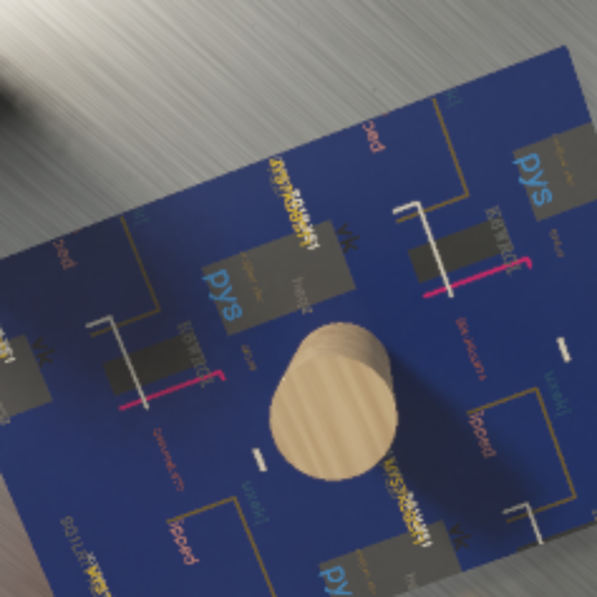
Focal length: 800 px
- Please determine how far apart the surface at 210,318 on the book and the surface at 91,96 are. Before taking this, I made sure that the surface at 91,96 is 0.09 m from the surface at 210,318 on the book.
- 0.09 m
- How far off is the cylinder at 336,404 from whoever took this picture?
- 0.21 m
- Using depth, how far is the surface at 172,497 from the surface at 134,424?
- 0.03 m
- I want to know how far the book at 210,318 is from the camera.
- 0.28 m
